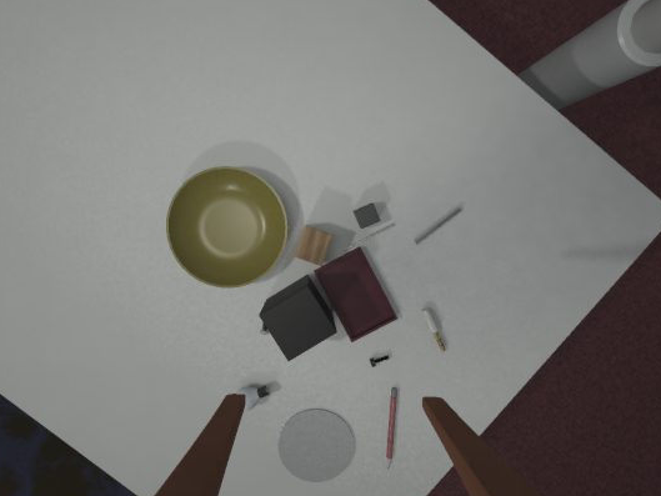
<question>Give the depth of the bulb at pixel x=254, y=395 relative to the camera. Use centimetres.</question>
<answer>around 47.5 centimeters</answer>
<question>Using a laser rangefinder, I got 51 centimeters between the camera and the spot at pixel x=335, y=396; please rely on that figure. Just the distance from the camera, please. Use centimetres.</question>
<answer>51 centimeters</answer>
